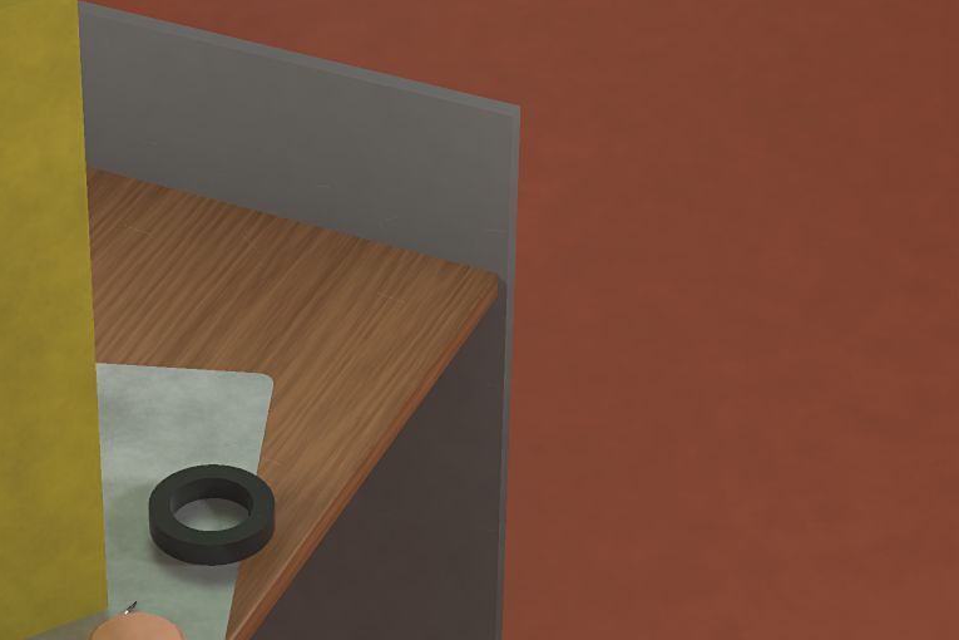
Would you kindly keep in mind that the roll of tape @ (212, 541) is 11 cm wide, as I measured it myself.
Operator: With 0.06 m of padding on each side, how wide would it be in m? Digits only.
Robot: 0.23
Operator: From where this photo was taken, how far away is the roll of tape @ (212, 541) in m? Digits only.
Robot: 2.93
